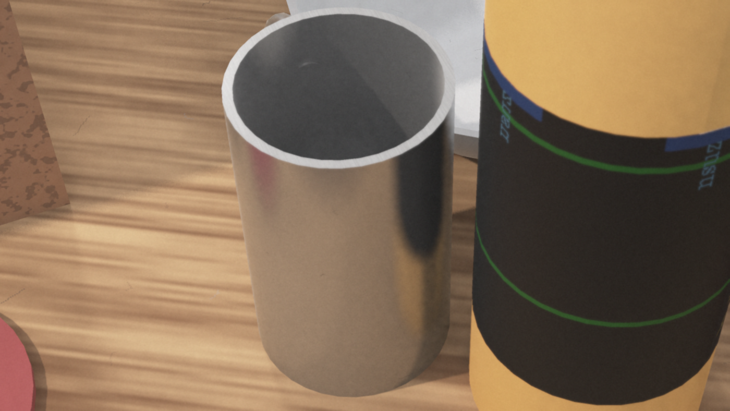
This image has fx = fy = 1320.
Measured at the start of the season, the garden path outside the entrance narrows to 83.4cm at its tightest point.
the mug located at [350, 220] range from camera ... 36.7cm
